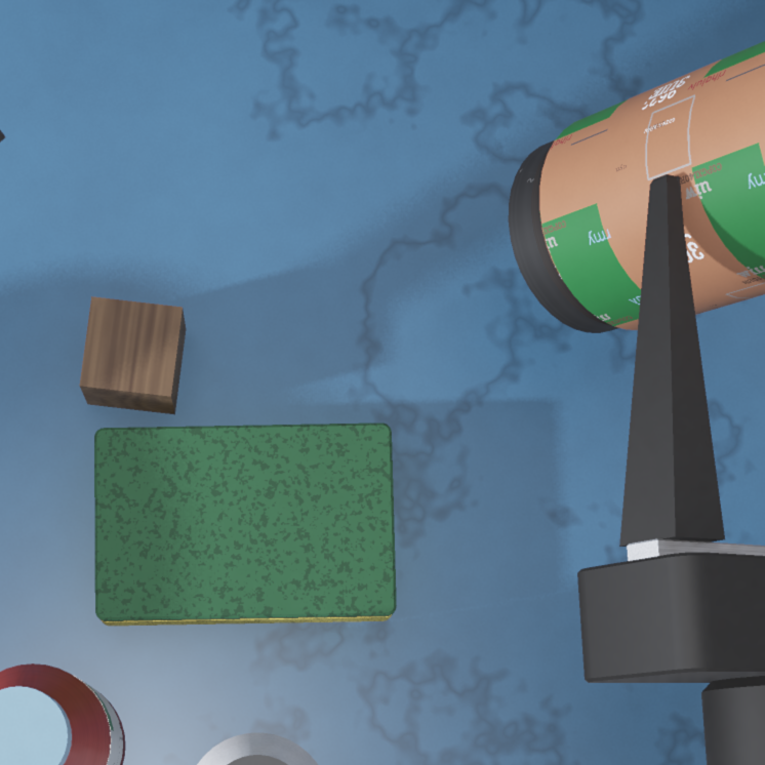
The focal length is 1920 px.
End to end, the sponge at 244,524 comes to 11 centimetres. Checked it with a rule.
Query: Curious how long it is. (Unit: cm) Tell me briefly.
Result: It's 11 centimetres long.
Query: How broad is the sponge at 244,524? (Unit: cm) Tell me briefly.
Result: 7.3 centimetres wide.
